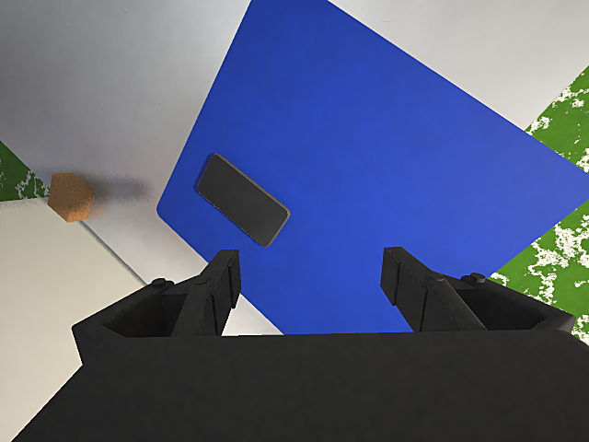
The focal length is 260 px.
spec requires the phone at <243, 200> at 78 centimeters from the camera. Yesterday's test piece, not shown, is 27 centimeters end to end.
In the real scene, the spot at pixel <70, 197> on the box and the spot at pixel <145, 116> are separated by 22.2 centimeters, point to point.
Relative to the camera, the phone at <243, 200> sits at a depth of 38.2 centimeters.
